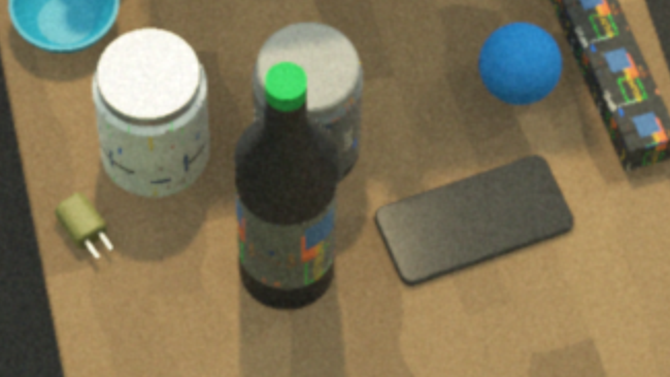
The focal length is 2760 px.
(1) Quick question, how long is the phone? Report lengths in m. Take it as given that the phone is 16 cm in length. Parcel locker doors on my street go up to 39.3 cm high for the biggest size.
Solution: 0.16m
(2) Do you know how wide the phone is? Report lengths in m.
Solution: 0.08m
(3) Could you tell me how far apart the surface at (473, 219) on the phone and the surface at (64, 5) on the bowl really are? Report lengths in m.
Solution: 0.43m
